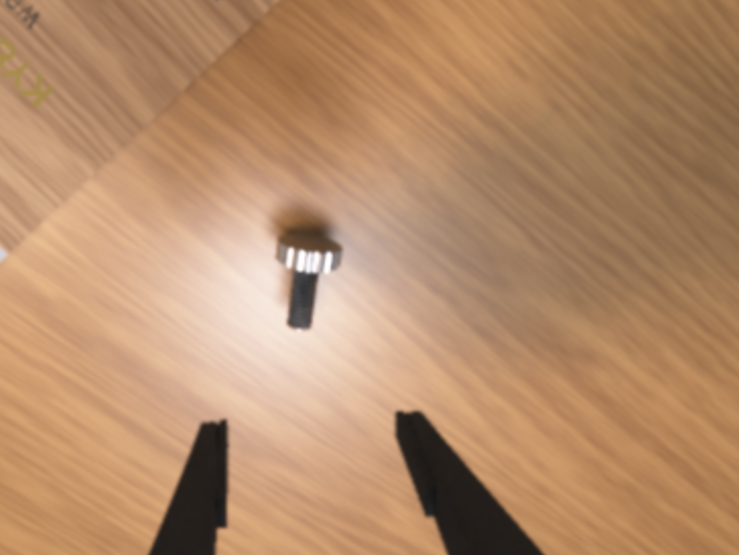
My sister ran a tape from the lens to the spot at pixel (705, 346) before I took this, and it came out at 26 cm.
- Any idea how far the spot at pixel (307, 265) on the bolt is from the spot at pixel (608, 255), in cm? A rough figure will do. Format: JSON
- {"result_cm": 10}
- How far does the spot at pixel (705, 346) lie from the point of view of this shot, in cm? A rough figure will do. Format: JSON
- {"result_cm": 26}
